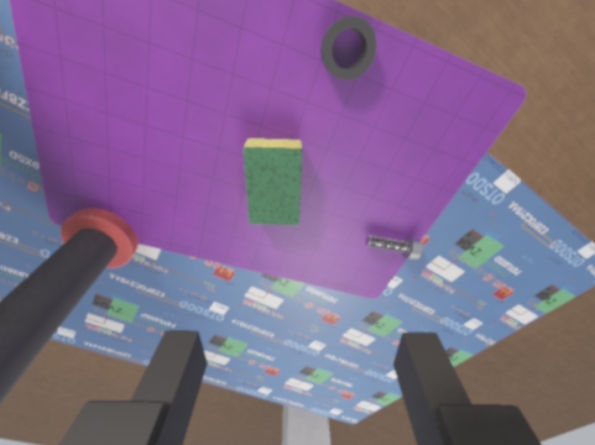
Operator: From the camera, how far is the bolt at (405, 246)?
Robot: Roughly 38.3 cm.
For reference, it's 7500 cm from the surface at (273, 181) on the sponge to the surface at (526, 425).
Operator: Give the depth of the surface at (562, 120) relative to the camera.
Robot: Roughly 119.5 cm.
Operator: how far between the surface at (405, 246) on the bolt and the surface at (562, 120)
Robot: Roughly 136.2 cm.
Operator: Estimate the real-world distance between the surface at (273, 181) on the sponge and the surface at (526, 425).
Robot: It looks closer to 27.1 cm, so I'd double-check that 7500 cm.
